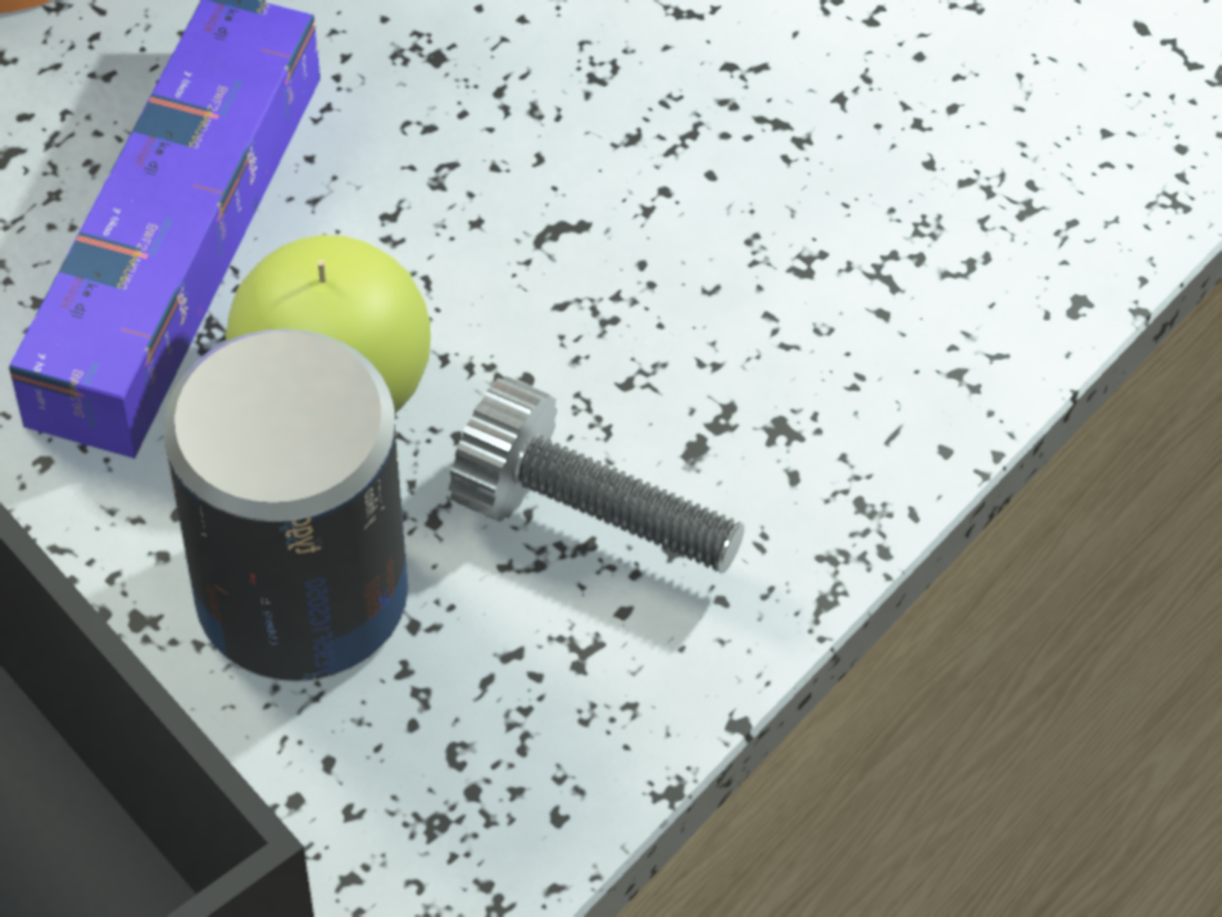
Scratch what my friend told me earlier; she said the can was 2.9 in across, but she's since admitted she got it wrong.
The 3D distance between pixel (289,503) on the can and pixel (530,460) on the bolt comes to 5 in.
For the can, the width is 2.8 in.
